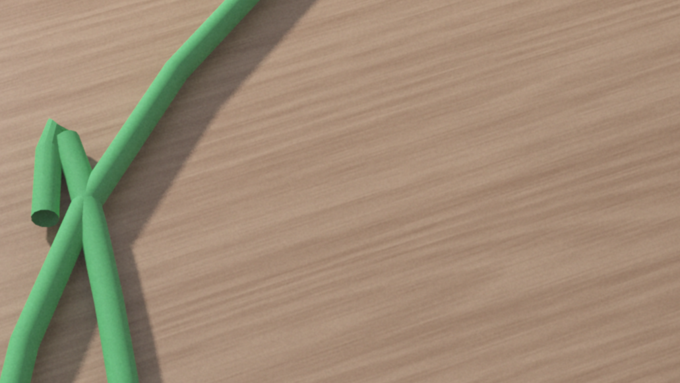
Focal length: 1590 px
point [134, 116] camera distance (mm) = 338
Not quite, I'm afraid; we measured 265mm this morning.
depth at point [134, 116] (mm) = 265
